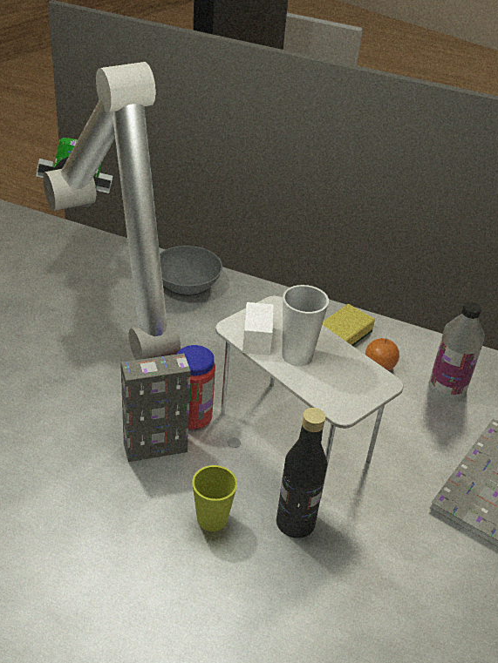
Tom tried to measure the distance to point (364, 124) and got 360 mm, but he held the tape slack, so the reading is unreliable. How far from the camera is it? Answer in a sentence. It's about 1777 mm away.
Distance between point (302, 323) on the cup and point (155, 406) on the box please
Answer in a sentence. My estimate is 263 mm.
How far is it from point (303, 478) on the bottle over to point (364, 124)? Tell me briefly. Estimated: 919 mm.
